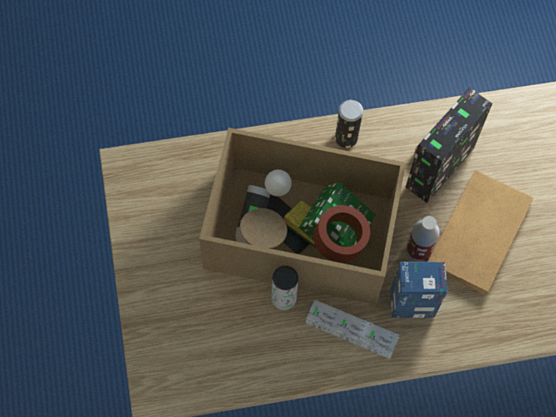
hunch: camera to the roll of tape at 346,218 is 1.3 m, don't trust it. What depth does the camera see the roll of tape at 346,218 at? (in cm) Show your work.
Physical size ~ 10.7 cm
Endpoints: (318, 222), (365, 246)
Apparent size = sqrt((365 - 318)**2 + (246 - 222)**2) = 53 px
Focal length ~ 1040 px
Distance from the camera = focal length * physical size / apparent size = 1040 * 10.7 / 53 = 210.0 cm
